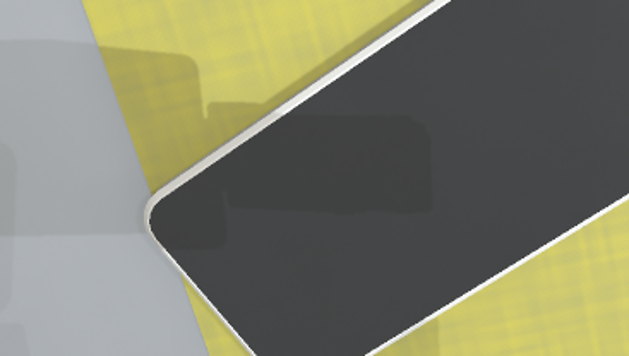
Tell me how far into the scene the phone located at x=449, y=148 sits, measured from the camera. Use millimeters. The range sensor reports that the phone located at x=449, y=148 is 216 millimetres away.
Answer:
216 millimetres
